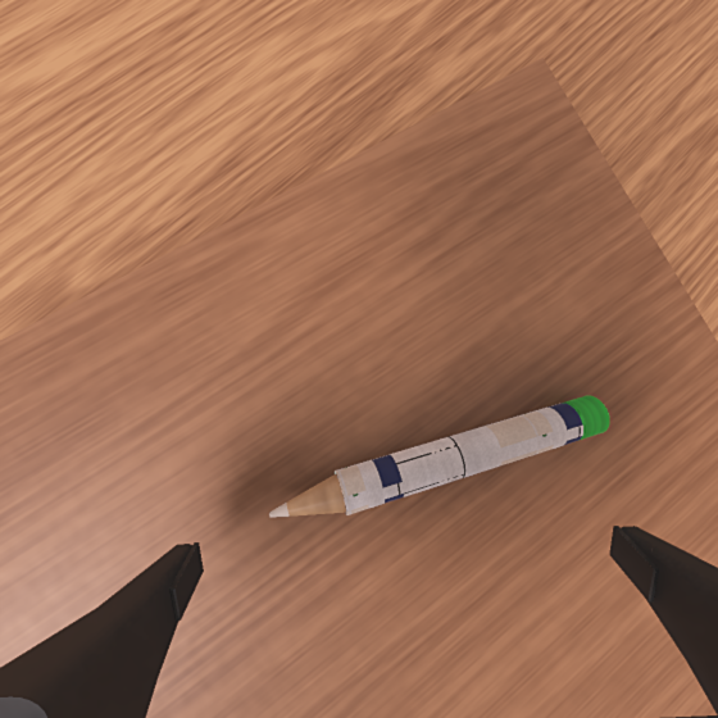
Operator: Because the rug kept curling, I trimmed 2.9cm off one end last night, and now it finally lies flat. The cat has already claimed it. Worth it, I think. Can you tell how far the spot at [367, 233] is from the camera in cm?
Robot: around 13.5cm
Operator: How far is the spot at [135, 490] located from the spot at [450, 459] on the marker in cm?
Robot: around 8.9cm
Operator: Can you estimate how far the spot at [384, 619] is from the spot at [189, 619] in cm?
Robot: around 5.6cm
